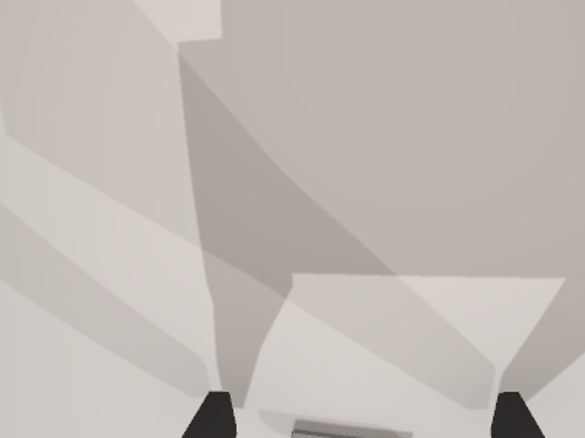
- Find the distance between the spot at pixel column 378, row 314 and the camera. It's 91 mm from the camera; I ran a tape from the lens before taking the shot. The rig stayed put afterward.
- 91 mm
